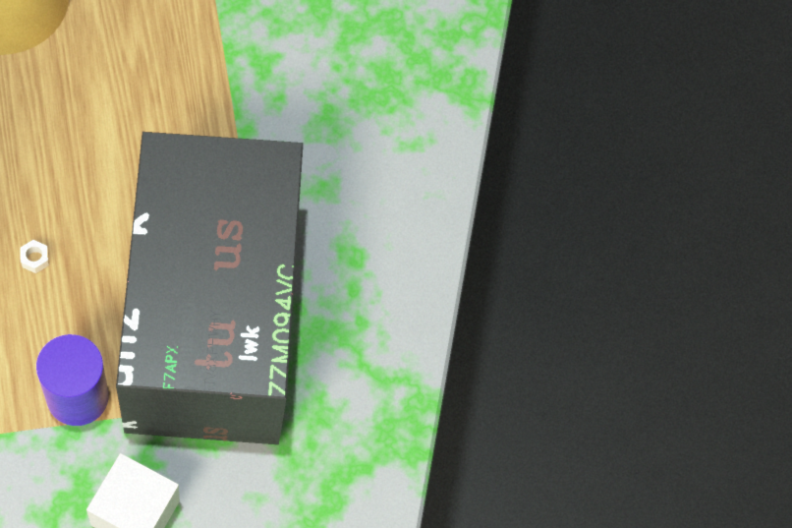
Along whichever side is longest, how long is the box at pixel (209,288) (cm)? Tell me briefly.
The overall length of the box at pixel (209,288) works out to 13.6 cm.
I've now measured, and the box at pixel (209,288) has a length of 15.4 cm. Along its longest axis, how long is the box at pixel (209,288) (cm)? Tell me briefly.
The true length of the box at pixel (209,288), not its pixel size, is 15.4 cm.
